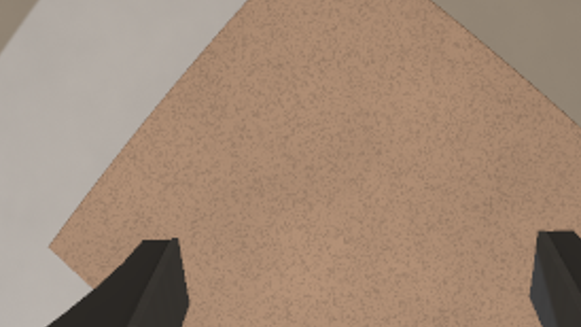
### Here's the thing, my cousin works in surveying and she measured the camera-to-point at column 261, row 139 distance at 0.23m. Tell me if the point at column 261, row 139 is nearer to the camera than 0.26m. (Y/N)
Y

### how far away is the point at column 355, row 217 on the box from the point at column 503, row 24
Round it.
~0.15m

